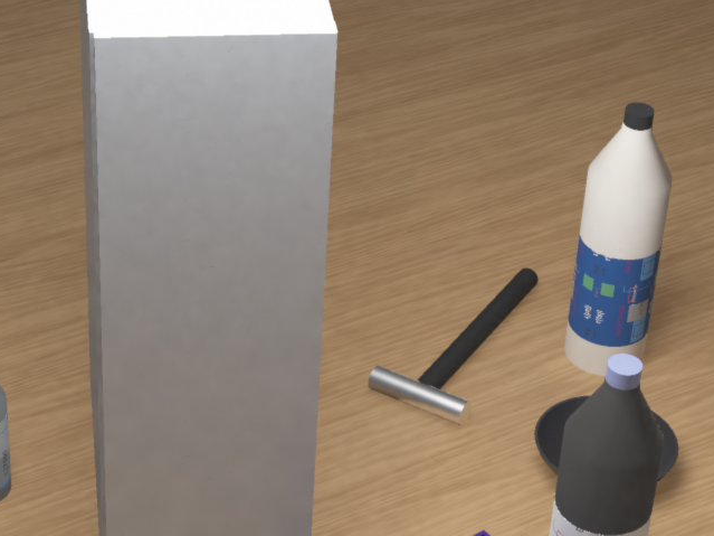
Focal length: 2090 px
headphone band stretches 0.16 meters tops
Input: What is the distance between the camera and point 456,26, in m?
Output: Depth: 2.91 meters.
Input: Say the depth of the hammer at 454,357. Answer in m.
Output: Close to 2.25 meters.
